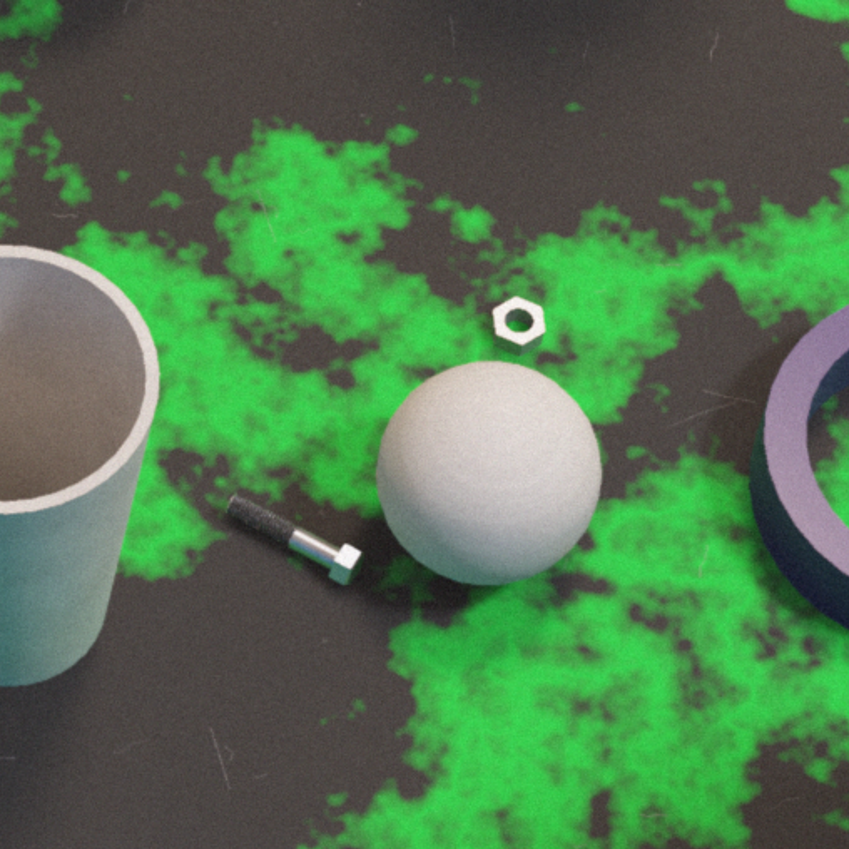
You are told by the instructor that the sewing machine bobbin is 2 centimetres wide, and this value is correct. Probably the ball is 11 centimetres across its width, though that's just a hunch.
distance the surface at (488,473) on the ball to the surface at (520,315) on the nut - 9 centimetres
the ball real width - 6 centimetres
